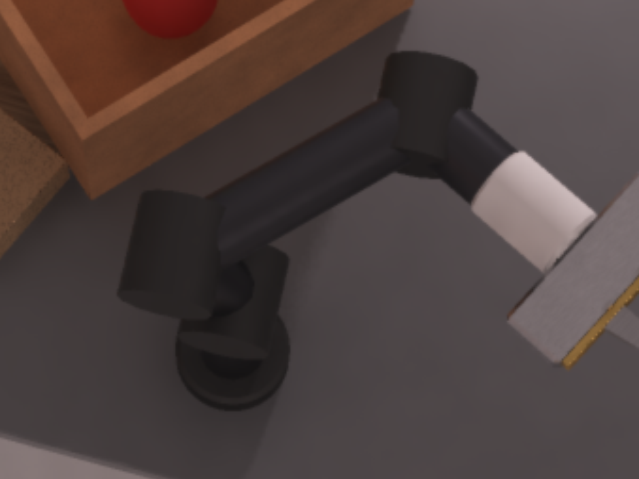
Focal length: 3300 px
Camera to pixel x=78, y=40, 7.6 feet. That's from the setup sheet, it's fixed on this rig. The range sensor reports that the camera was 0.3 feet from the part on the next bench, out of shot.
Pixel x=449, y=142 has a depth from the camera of 6.7 feet.
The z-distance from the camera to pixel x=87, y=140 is 7.1 feet.
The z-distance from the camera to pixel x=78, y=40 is 7.6 feet.
